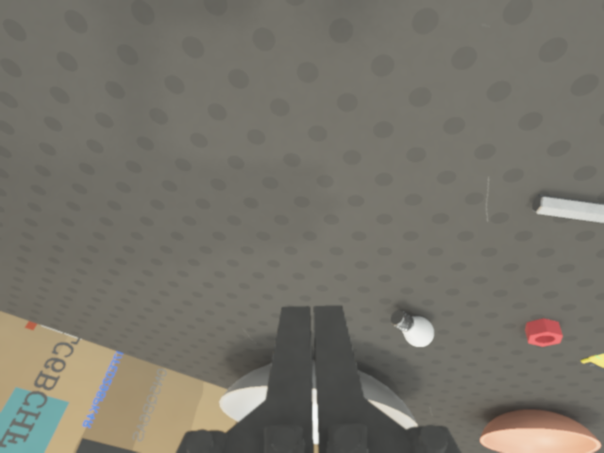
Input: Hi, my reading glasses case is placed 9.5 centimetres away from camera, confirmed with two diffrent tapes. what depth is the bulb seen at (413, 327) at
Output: Estimated at 27.1 centimetres.
